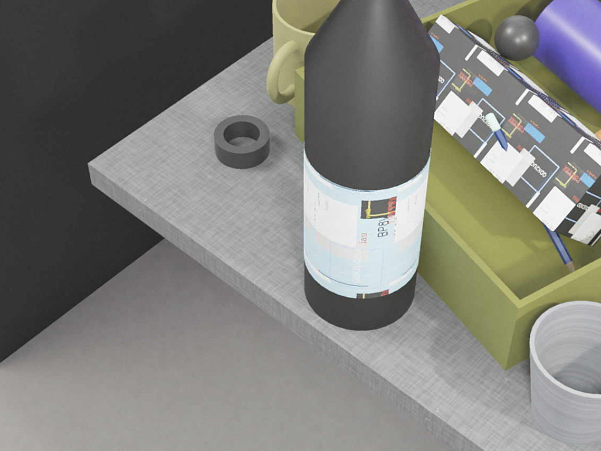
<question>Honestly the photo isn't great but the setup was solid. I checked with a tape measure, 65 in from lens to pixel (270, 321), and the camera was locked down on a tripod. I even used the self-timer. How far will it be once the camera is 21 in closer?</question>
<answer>44 in.</answer>
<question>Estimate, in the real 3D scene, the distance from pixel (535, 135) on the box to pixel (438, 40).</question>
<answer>5.3 in.</answer>
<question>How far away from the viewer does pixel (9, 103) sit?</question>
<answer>53.6 in.</answer>
